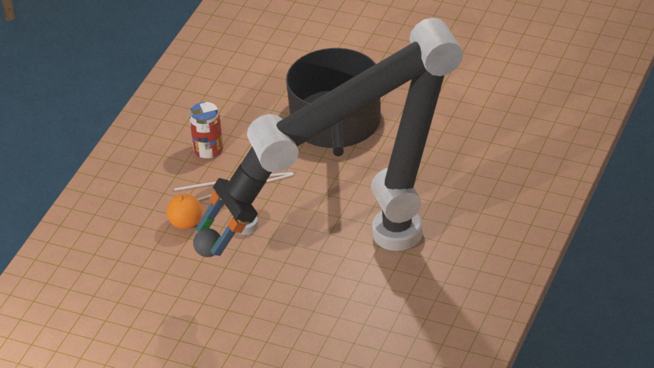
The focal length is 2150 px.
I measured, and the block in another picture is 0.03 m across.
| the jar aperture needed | 0.06 m |
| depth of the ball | 4.15 m |
